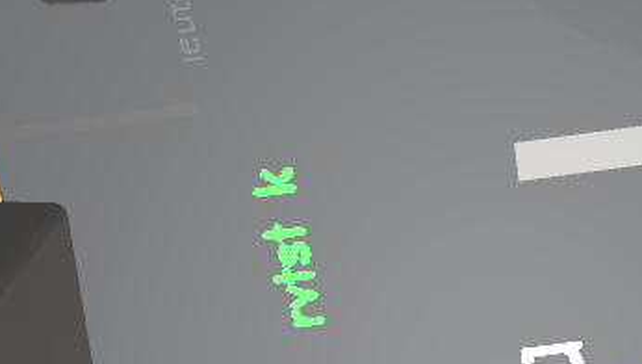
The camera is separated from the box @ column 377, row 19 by 6 in.
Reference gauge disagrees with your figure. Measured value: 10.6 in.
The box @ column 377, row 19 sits 10.6 in from the camera.
